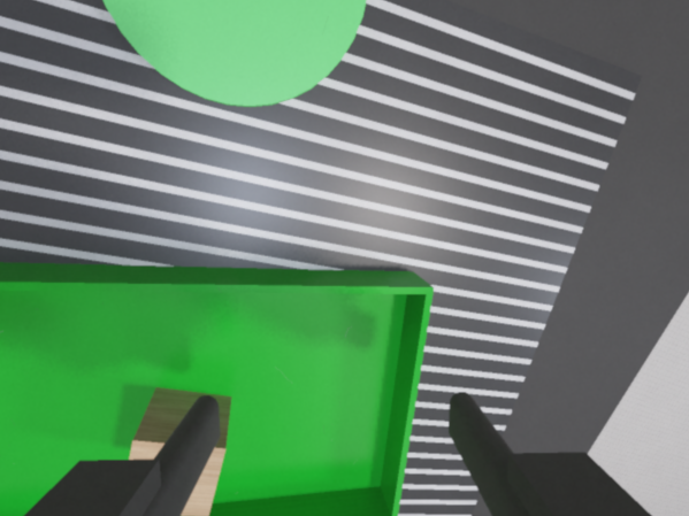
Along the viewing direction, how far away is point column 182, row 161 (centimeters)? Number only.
14.7
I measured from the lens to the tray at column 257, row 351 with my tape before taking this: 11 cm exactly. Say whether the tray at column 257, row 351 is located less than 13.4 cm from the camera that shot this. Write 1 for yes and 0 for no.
1
